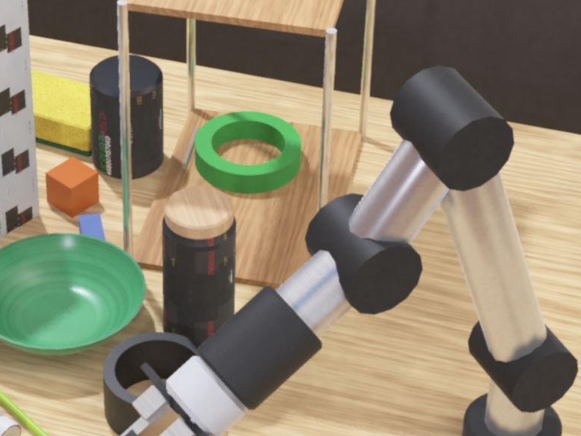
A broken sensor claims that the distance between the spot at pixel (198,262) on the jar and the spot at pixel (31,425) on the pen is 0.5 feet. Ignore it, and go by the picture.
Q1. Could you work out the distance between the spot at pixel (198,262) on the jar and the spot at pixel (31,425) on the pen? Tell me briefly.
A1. About 0.7 feet.

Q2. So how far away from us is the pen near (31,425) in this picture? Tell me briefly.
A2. About 5.7 feet.

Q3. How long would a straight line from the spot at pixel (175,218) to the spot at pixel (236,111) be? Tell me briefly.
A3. Roughly 1.3 feet.

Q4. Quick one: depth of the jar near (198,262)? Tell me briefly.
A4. Looks like 5.7 feet.

